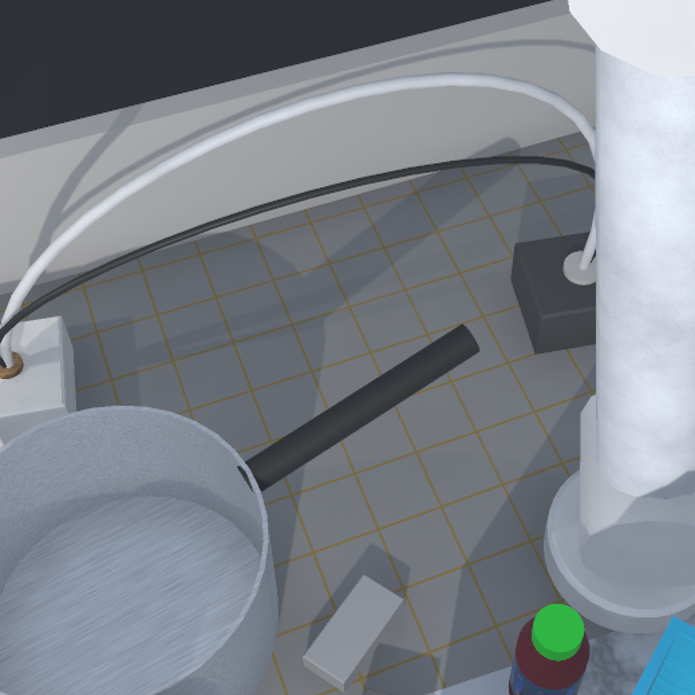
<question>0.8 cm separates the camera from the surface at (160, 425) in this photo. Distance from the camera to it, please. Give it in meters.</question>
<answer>It looks closer to 0.8 metres, so I'd double-check that 0.8 cm.</answer>
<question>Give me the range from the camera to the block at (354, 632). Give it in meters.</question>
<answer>Roughly 0.798 metres from the viewpoint.</answer>
